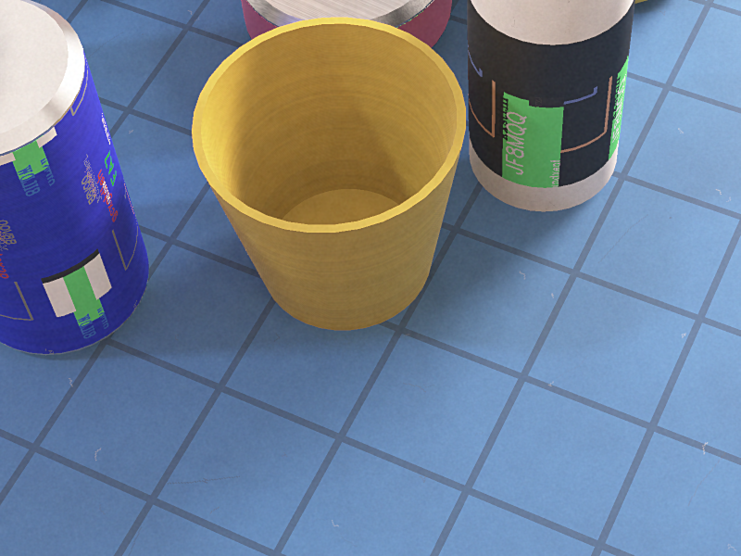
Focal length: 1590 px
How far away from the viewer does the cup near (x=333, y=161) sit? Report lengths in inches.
23.2
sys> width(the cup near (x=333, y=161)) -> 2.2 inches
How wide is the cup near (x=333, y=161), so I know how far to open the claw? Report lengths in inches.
2.2
